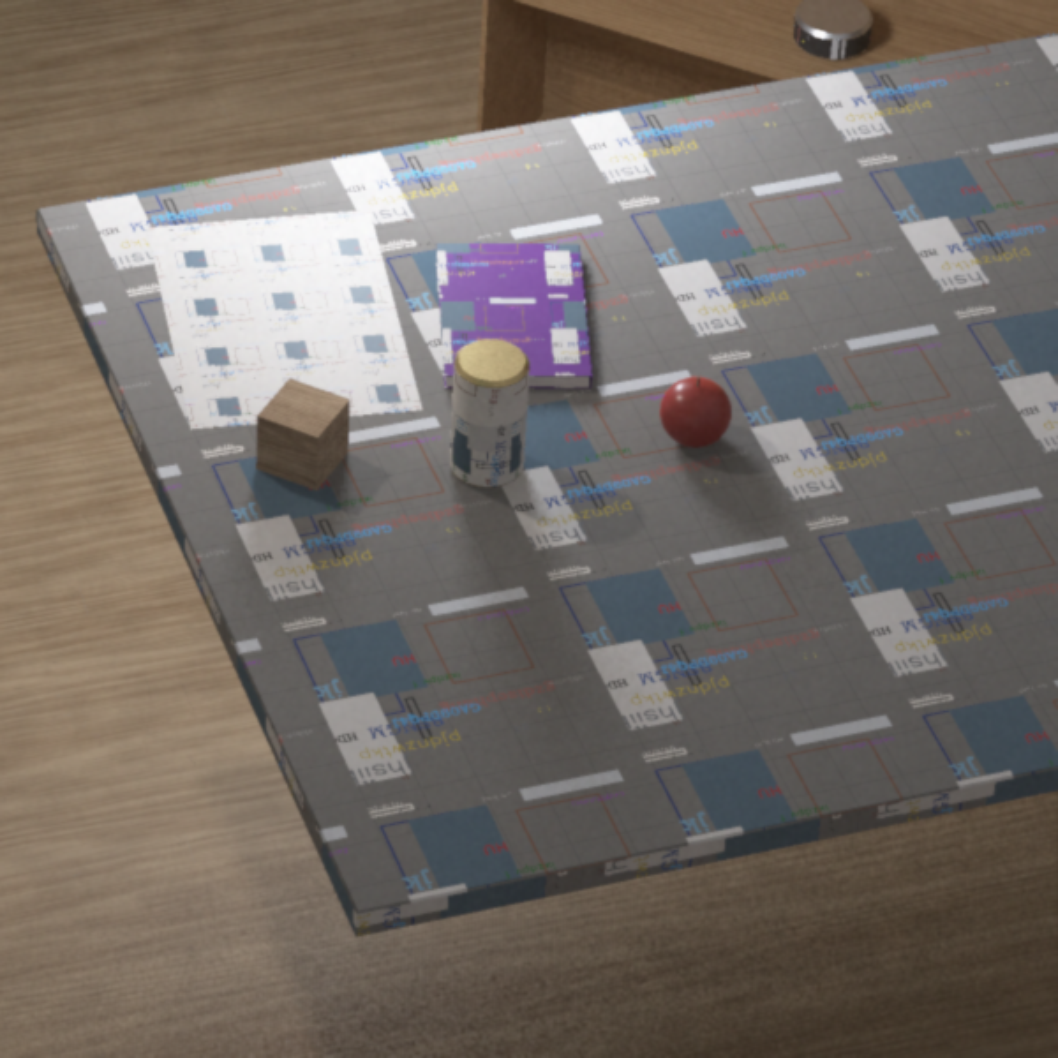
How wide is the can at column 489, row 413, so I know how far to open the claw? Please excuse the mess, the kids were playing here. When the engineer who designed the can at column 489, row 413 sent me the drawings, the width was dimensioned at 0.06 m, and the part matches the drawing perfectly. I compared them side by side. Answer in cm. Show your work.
True size = 6.0 cm (as stated)
There's nothing to calculate: the width is 6.0 cm.
